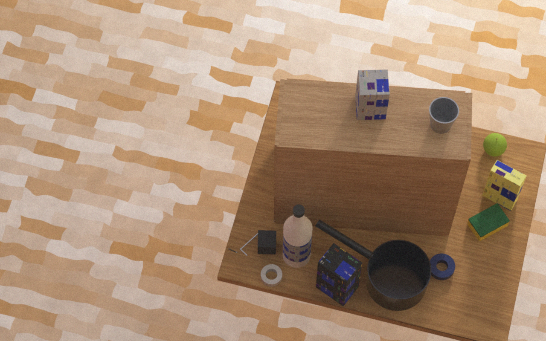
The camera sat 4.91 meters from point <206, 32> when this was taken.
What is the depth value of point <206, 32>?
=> 4.91 meters
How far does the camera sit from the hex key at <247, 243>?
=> 3.88 meters
